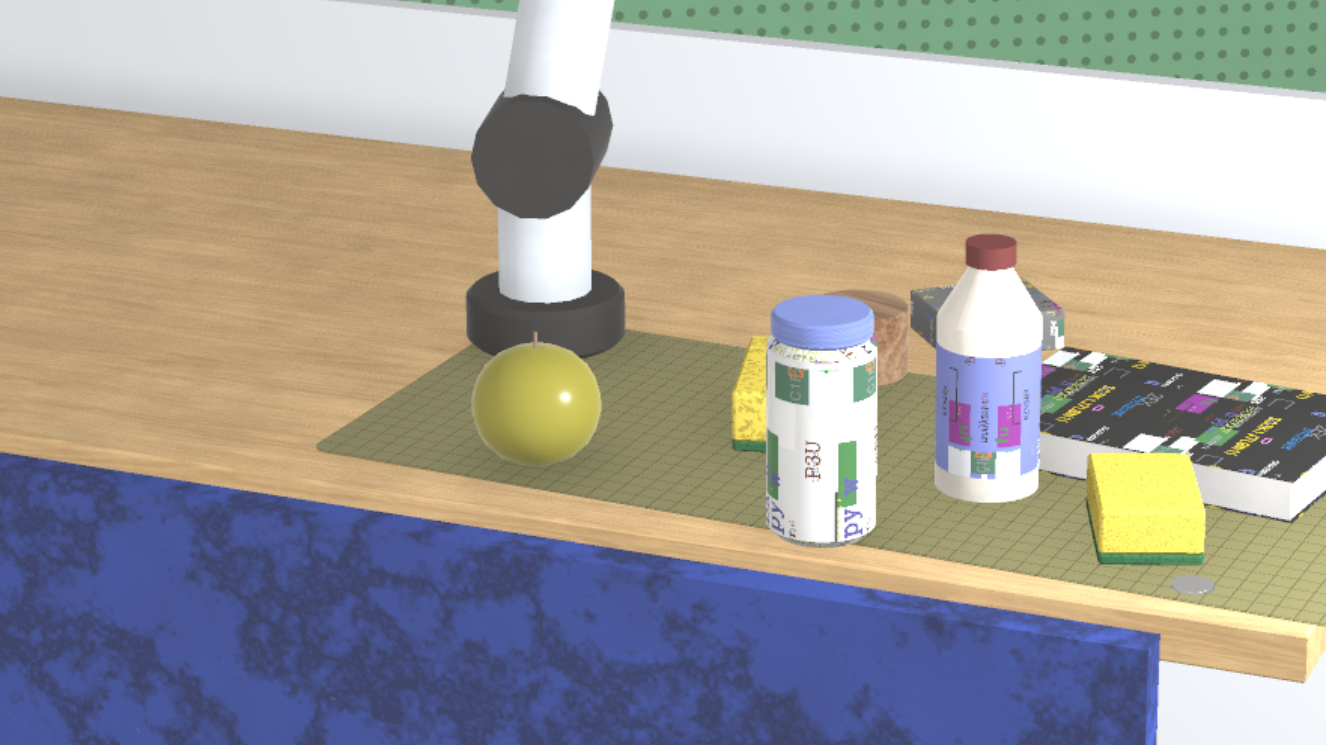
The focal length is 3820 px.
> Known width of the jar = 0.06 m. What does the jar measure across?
0.06 m
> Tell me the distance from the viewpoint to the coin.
Approximately 2.05 m
